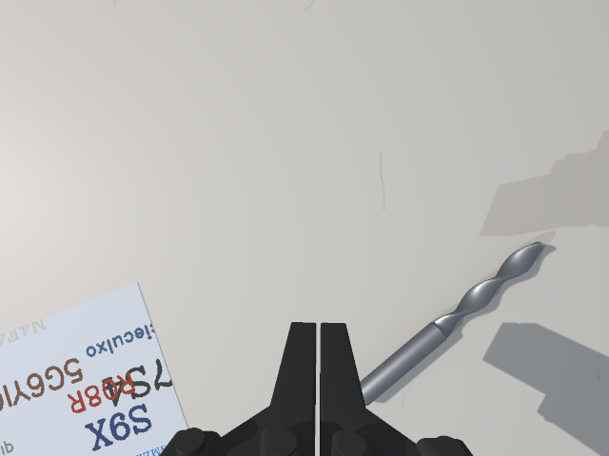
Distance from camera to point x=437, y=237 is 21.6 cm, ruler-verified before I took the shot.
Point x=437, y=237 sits 21.6 cm from the camera.
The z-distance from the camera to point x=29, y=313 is 22.2 cm.
